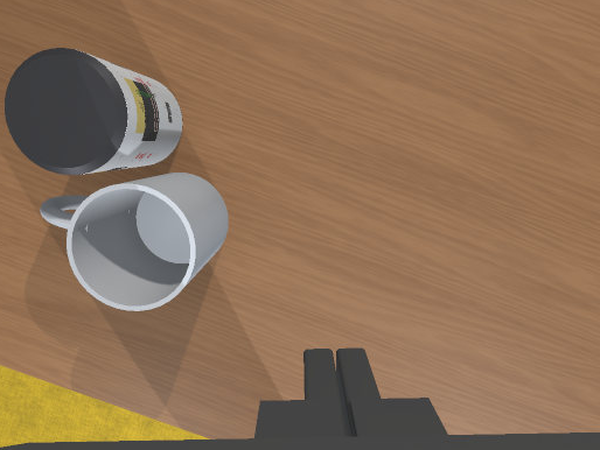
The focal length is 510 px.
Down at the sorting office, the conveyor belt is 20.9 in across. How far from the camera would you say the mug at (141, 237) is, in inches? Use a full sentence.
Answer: The range from the camera to the mug at (141, 237) is 15.7 in.
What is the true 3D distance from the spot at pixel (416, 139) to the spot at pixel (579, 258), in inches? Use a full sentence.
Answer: Measured point to point, the spot at pixel (416, 139) and the spot at pixel (579, 258) are 6.3 in apart.
